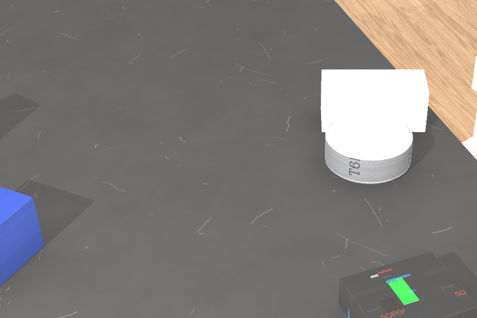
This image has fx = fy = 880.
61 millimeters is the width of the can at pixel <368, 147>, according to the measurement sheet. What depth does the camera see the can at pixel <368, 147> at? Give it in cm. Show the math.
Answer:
True size = 6.1 cm (as stated)
Edges: (325, 147), (411, 147)
Apparent size = 411 - 325 = 86 px
Distance from the camera = focal length * true size / apparent size = 880 * 6.1 / 86 = 62.4 cm
